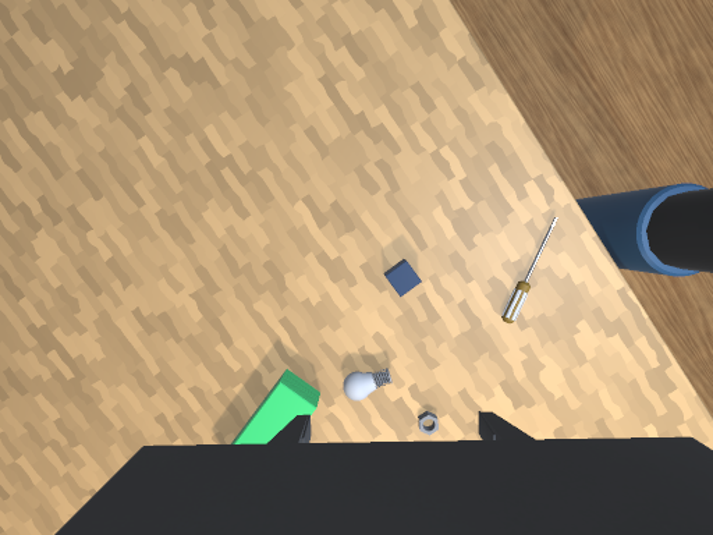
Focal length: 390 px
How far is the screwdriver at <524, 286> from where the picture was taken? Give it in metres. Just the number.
0.385
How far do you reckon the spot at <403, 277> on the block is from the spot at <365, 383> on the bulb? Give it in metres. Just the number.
0.111
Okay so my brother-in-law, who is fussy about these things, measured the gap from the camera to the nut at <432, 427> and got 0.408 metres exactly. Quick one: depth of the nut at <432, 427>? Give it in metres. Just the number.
0.408
